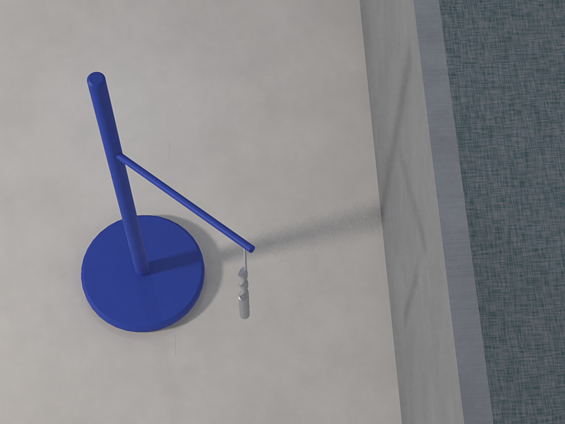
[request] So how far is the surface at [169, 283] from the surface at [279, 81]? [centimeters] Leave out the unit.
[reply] 26.5
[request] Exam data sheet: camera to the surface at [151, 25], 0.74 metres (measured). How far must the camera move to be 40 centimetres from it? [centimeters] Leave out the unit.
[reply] 34
